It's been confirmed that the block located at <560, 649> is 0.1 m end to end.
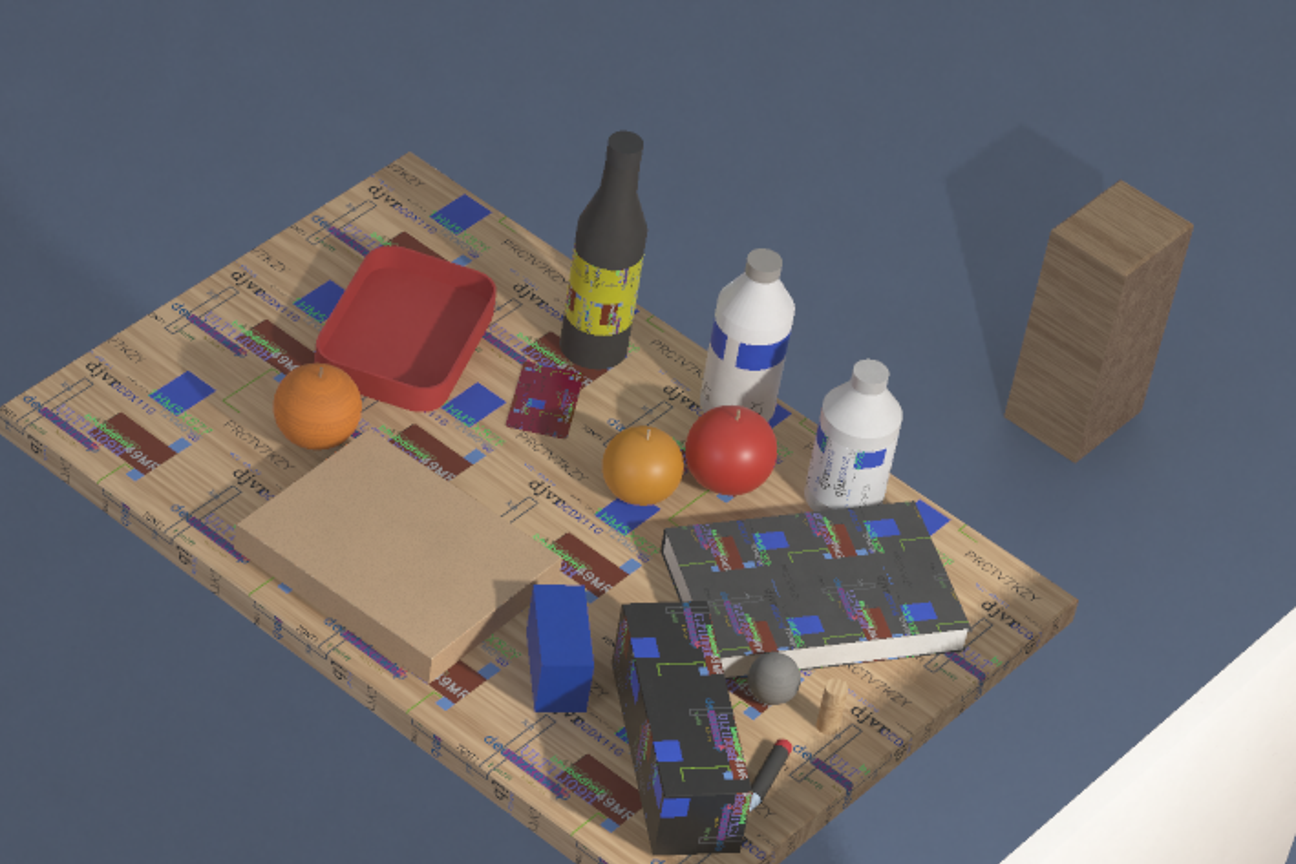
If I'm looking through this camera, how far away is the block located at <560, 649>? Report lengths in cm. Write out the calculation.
Physical size ≈ 10.0 cm (from the question)
Opposite edges: (560, 585), (560, 711)
Size in the image = 711 - 585 = 126 px
Focal length ≈ 4330 px
Depth = focal length · physical size / size in the image = 4330 · 10.0 / 126 = 343.7 cm
